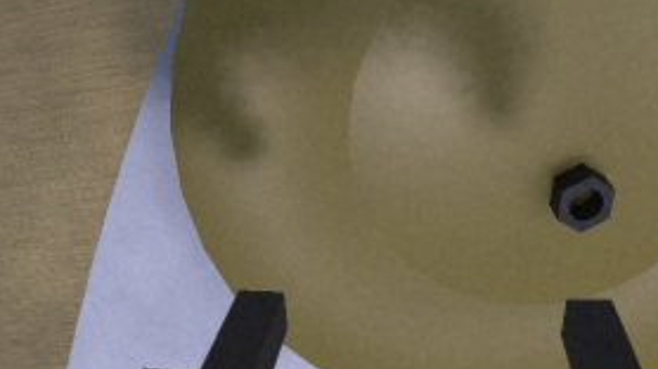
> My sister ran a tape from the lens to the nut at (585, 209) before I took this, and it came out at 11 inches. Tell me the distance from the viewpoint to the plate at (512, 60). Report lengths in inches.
9.9
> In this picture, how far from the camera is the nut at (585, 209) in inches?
11
